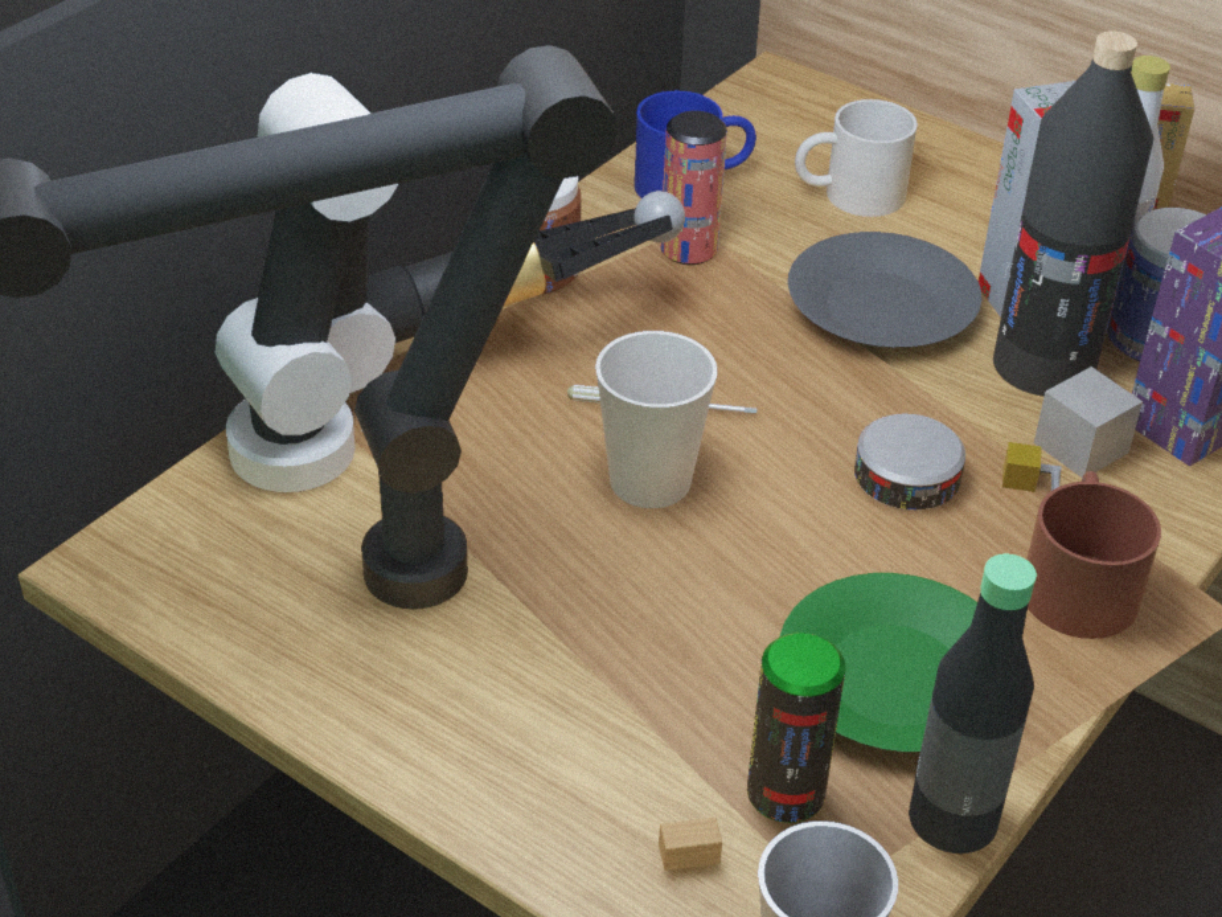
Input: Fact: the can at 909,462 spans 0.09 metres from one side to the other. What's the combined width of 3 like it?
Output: 0.27 metres
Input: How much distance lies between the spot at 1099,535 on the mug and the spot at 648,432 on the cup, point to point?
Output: 0.38 metres
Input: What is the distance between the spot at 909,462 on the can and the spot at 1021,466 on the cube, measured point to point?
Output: 0.1 metres
